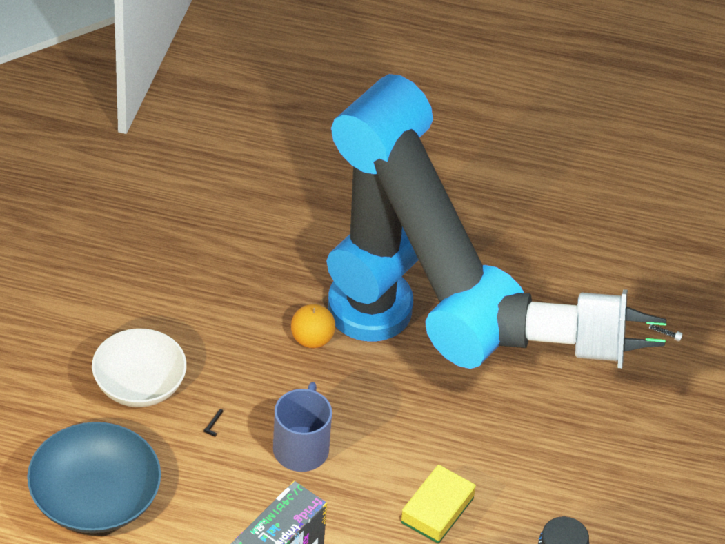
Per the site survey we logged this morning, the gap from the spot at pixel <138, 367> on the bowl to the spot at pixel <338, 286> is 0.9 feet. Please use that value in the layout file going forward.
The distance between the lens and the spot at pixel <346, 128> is 9.4 feet.
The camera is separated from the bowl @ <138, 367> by 10.1 feet.
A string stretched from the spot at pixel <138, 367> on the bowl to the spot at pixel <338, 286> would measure 0.9 feet.
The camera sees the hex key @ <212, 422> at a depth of 9.9 feet.
